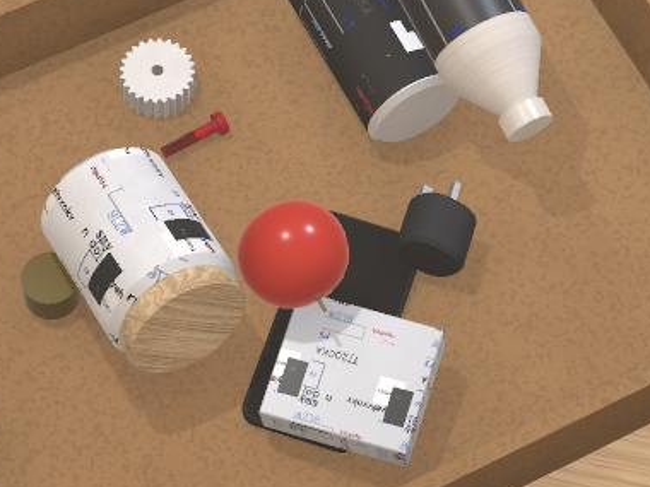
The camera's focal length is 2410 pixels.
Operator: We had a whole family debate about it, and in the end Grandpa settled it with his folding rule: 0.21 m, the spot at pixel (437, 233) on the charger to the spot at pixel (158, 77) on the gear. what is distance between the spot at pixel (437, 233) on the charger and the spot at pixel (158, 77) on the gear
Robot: 0.21 m
